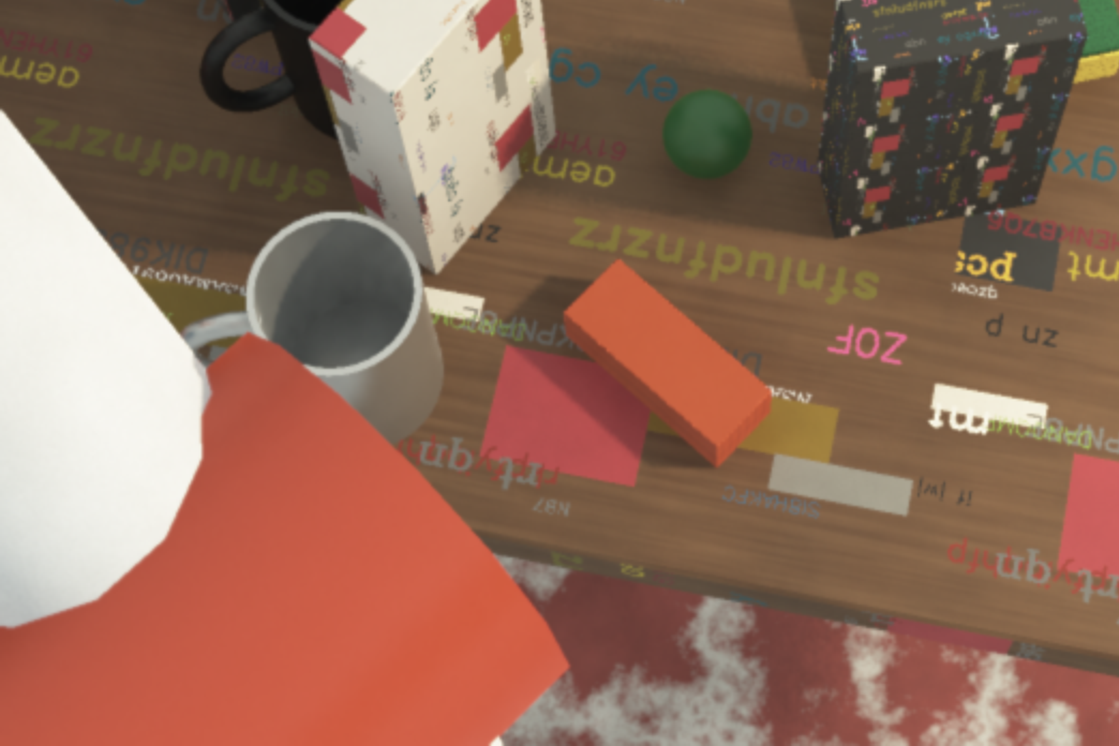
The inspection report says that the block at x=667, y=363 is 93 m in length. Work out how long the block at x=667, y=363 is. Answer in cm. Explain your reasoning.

93 m can't be right, so I'll go by the picture.
Distance ≈ 109.4 cm
Endpoints: (585, 291), (748, 433)
Size in pixels = √((748 − 585)² + (433 − 291)²) = 216 px
Focal length ≈ 2570 px
Real size = distance × size in pixels ÷ focal length = 109.4 × 216 ÷ 2570 = 9.2 cm
